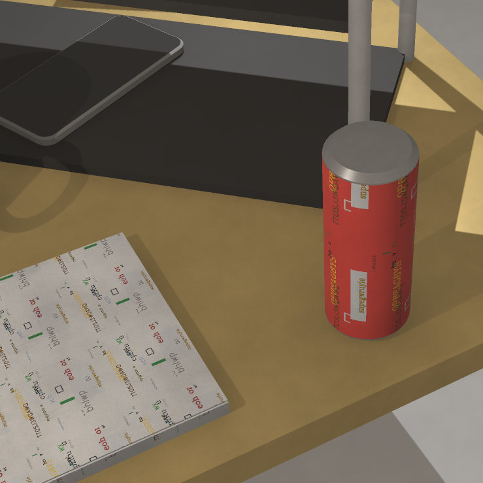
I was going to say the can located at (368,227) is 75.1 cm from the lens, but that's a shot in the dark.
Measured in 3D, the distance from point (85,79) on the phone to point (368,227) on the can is 33.9 cm.
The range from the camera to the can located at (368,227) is 60.1 cm.
